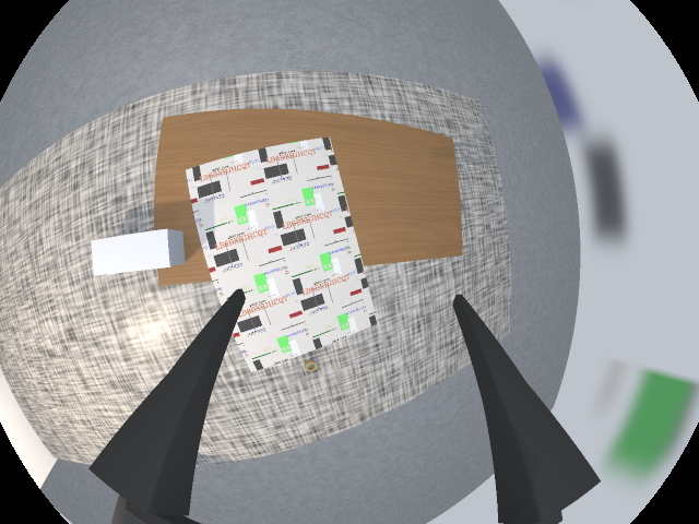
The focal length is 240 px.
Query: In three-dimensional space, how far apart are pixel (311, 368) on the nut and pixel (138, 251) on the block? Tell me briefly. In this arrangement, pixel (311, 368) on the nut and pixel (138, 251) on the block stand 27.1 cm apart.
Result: Based on your figure, 27.1 cm.
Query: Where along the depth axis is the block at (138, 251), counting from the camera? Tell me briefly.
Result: The camera is 18.1 cm from the block at (138, 251).
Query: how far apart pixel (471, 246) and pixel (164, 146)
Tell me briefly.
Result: 53.5 cm
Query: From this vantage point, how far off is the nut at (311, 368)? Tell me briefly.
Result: Depth: 31.8 cm.
